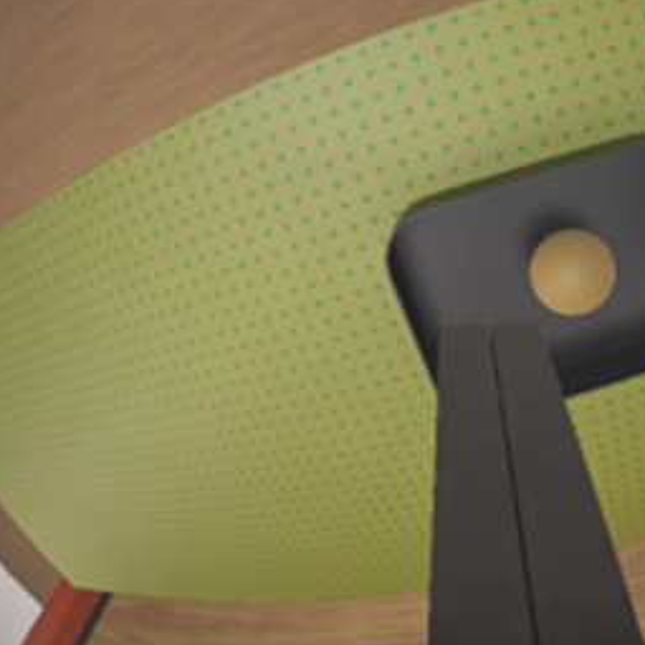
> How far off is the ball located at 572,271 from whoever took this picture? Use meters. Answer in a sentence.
The z-distance from the camera to the ball located at 572,271 is 0.322m.
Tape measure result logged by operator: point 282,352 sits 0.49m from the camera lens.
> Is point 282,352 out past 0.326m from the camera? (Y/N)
Y
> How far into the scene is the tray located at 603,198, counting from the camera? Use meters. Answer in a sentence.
The camera sees the tray located at 603,198 at a depth of 0.346m.
